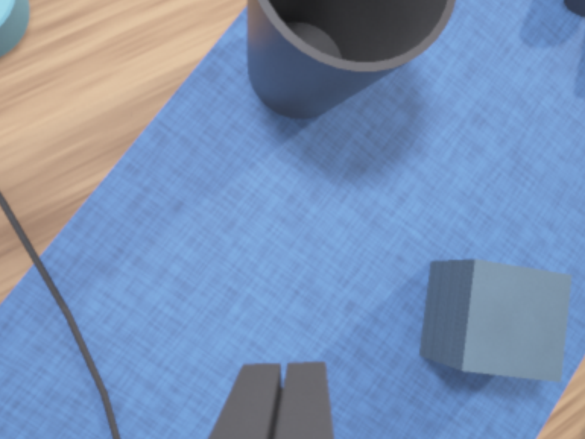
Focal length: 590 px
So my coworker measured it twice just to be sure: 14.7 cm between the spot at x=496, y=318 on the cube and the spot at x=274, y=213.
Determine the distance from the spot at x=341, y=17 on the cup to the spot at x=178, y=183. A string stretched from the spot at x=341, y=17 on the cup to the spot at x=178, y=183 would measure 14.1 cm.
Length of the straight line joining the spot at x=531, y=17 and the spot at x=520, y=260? Straight-line distance, the spot at x=531, y=17 to the spot at x=520, y=260: 17.4 cm.
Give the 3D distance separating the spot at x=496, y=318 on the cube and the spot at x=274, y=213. The spot at x=496, y=318 on the cube and the spot at x=274, y=213 are 14.7 cm apart.
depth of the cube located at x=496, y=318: Along the camera's viewing axis, the cube located at x=496, y=318 is 32.7 cm out.
